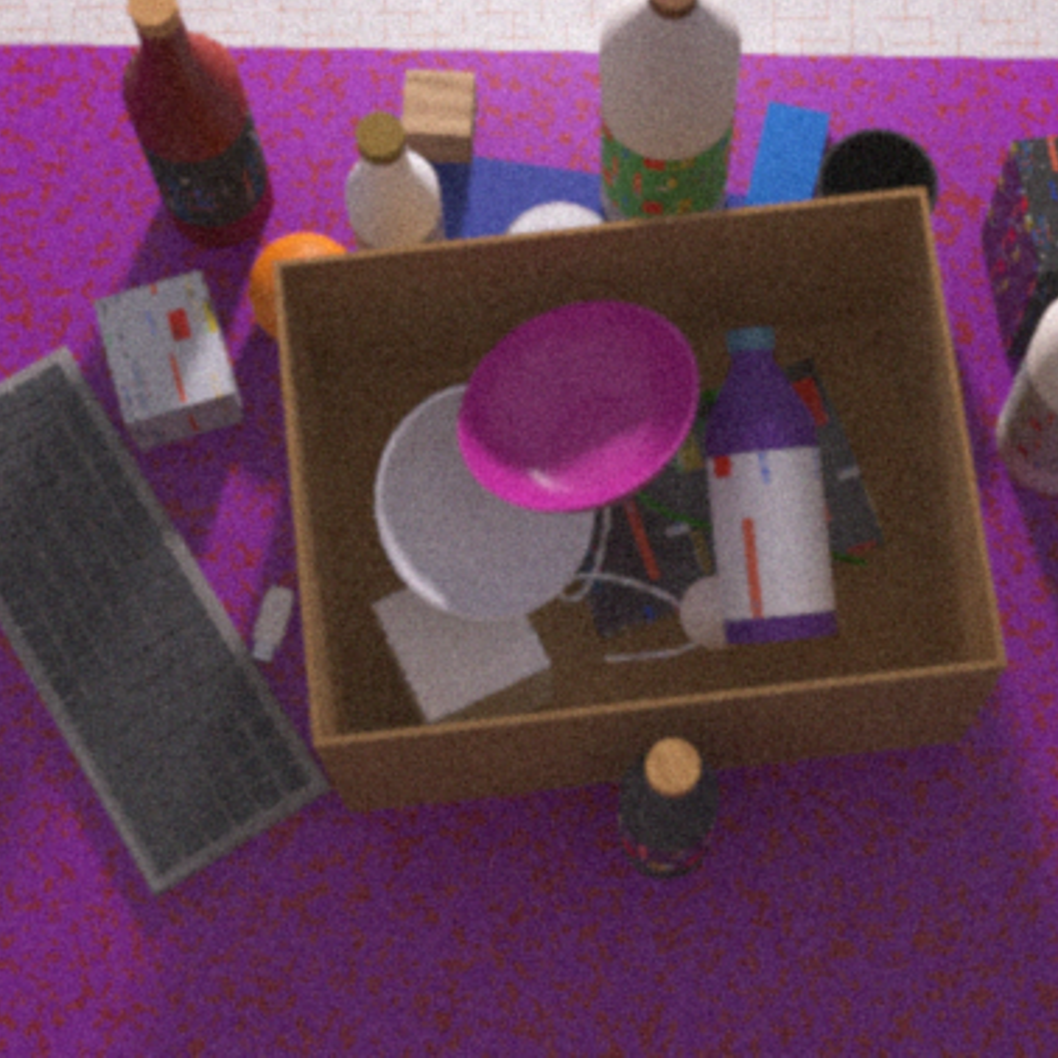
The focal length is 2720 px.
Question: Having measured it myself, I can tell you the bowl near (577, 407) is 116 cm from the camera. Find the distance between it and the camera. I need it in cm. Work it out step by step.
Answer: Depth ≈ 116.0 cm (from the question)
No estimate is needed, so the answer is 116.0 cm.
